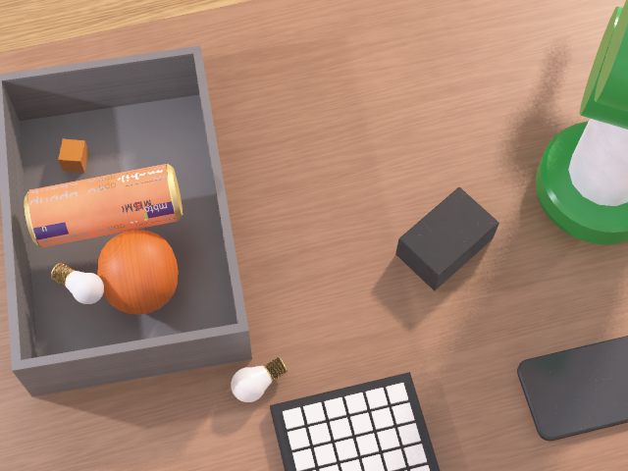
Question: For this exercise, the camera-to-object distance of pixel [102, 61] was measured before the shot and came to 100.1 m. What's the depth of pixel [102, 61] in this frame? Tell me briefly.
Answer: 100.1 m can't be right. It looks like about 100.1 centimetres.

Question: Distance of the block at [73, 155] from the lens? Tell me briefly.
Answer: Roughly 101.3 centimetres from the viewpoint.

